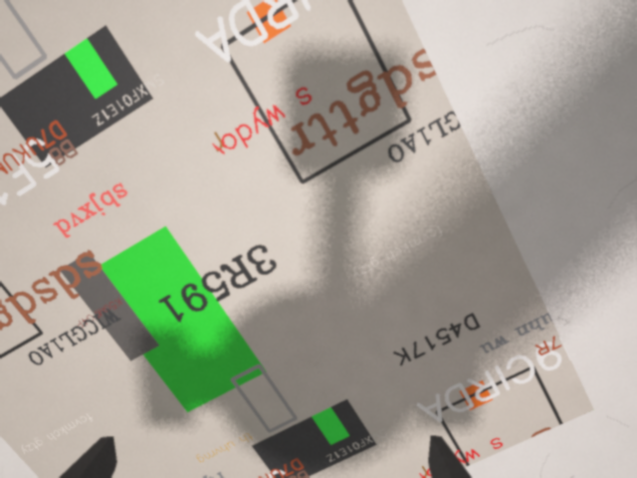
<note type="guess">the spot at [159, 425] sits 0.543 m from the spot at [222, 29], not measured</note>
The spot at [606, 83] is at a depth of 0.136 m.
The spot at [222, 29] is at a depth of 0.131 m.
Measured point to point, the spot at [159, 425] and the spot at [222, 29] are 0.147 m apart.
